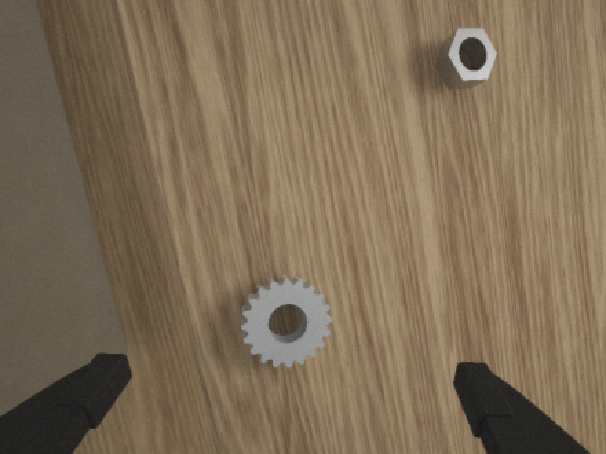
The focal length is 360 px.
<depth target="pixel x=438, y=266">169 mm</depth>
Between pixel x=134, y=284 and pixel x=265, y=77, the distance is 903 mm.
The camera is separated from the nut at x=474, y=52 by 168 mm.
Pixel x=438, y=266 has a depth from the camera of 169 mm.
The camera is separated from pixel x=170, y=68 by 149 mm.
